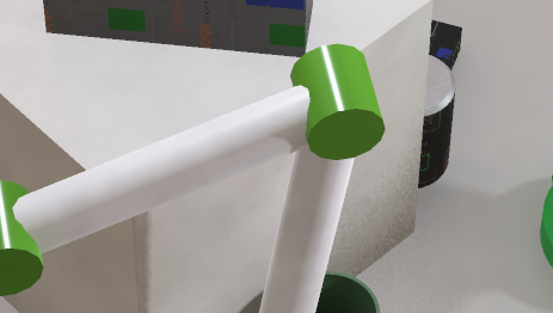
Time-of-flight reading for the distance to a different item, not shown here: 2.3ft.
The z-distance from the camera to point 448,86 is 7ft.
